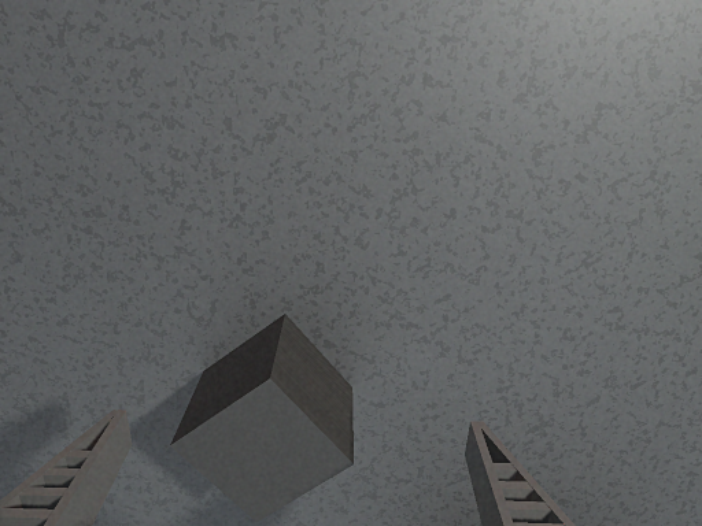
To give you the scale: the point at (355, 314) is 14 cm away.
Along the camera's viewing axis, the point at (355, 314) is 14 cm out.
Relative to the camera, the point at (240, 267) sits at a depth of 13.5 cm.
